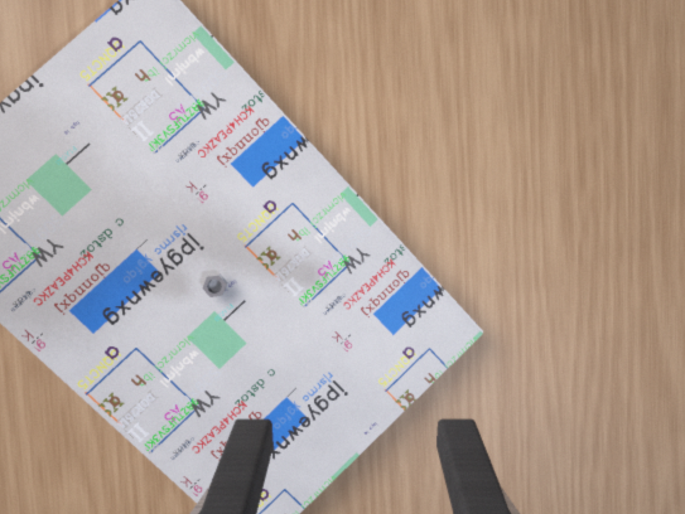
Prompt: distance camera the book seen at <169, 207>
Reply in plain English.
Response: It's about 8 in away.

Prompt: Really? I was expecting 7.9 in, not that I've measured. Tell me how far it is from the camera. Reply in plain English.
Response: I'd say 8 in.

